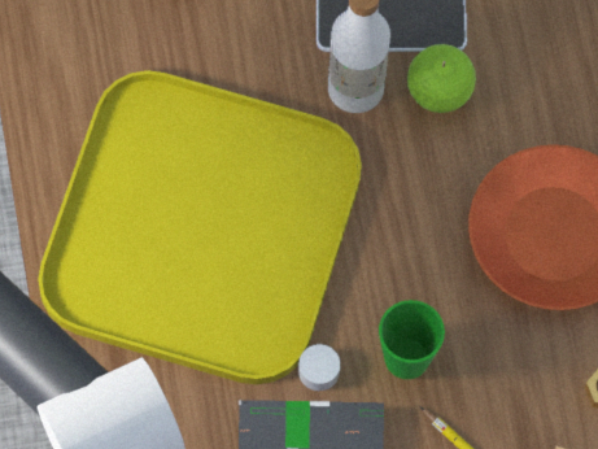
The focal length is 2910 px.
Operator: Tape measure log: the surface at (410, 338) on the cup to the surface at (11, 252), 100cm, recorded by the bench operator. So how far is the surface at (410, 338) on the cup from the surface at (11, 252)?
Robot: 100cm
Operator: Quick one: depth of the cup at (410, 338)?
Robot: 269cm
